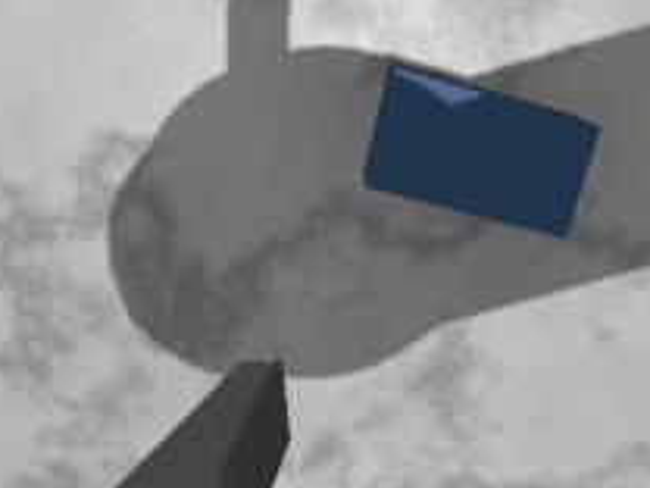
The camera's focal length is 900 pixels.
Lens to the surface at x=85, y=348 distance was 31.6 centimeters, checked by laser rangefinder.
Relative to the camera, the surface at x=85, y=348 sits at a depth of 31.6 centimeters.
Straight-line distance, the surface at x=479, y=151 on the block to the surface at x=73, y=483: 18.3 centimeters.
